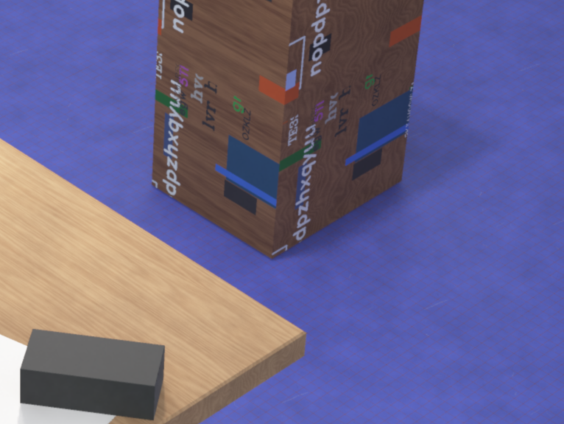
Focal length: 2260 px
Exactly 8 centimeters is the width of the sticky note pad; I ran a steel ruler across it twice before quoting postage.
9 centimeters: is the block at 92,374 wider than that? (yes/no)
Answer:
no
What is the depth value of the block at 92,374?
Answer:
180 centimeters
